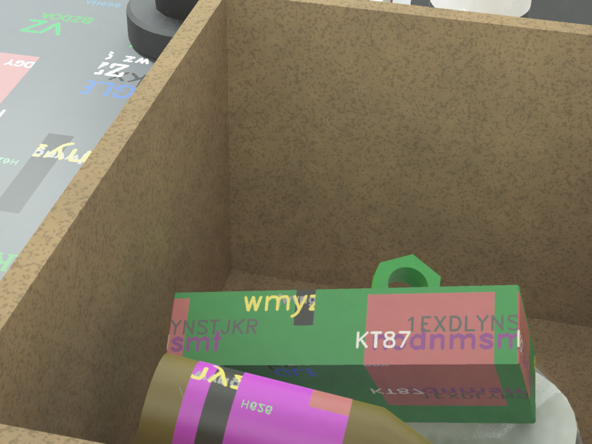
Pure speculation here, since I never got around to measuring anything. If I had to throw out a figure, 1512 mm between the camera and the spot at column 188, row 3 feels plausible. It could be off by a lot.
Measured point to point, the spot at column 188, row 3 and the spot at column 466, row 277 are 441 mm apart.
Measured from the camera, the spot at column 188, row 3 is 1093 mm away.
